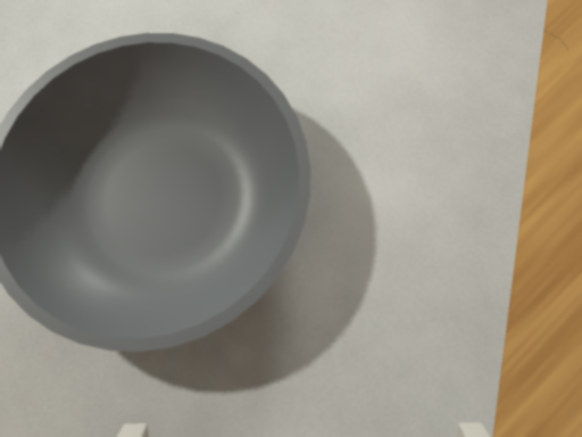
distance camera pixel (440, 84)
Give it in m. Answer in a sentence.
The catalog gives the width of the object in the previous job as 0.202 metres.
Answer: The depth is 0.146 metres.
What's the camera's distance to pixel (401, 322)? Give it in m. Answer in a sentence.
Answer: The camera is 0.129 metres from pixel (401, 322).
